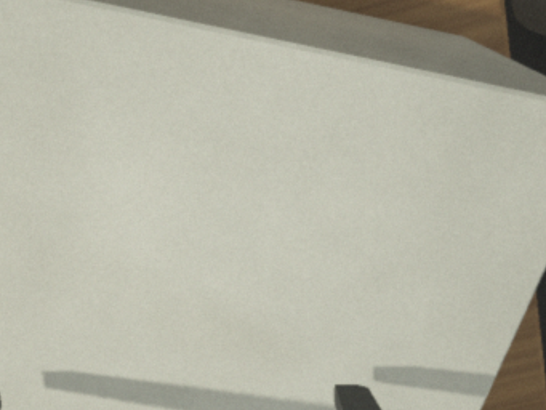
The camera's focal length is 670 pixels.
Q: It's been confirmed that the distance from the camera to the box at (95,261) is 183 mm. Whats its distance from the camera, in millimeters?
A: 183 mm.
